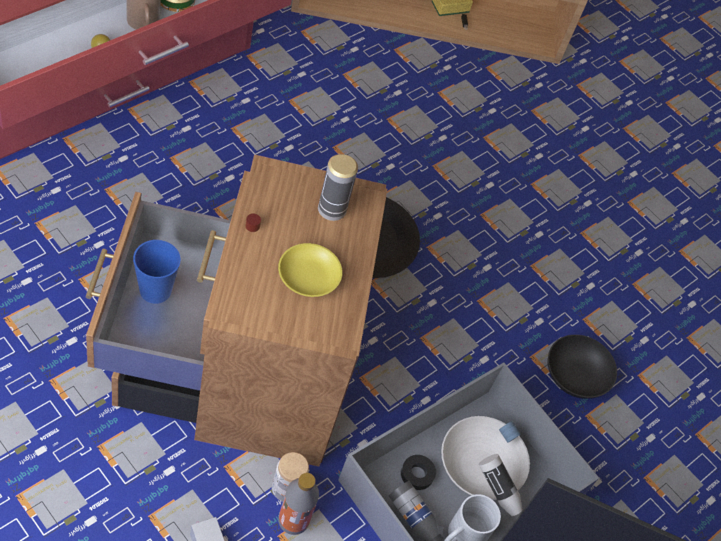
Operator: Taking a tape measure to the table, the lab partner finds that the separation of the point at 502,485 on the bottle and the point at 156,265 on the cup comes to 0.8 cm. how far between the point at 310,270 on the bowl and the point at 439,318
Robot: roughly 0.59 meters
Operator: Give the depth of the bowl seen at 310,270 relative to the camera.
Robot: roughly 1.98 meters
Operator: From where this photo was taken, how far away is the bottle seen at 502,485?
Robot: roughly 2.18 meters
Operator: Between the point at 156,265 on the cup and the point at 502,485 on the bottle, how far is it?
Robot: That 0.8 cm doesn't fit this picture. I'd estimate 0.8 meters.
